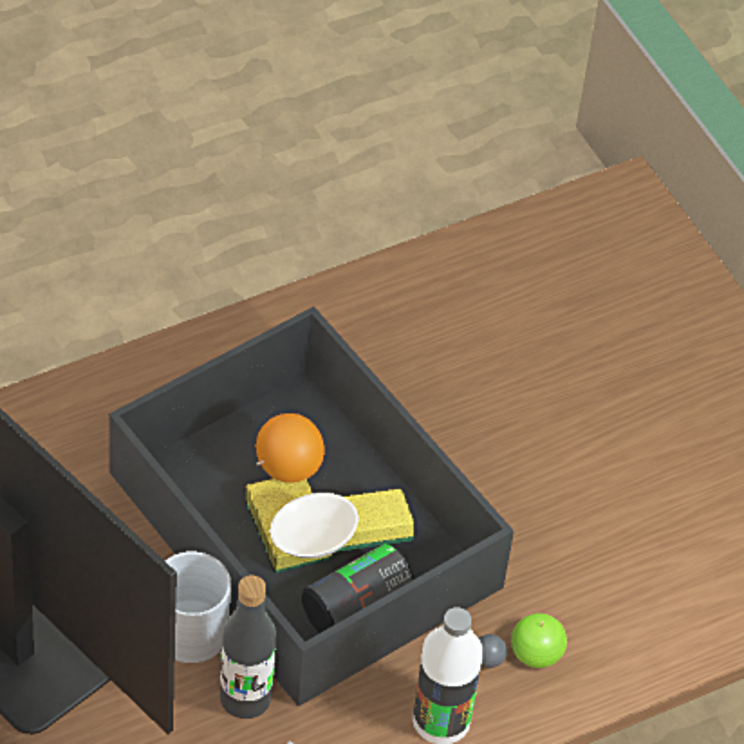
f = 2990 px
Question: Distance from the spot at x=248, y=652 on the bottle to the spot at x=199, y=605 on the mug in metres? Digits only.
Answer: 0.2

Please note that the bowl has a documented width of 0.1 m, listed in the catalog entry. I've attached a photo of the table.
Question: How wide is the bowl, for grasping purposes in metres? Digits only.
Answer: 0.1

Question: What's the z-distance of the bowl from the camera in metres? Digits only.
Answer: 3.5

